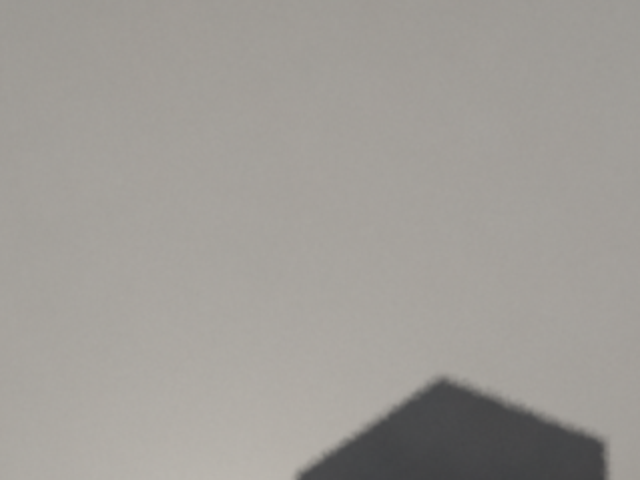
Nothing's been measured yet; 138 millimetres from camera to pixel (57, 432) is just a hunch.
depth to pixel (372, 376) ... 109 millimetres.
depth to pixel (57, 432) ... 111 millimetres.
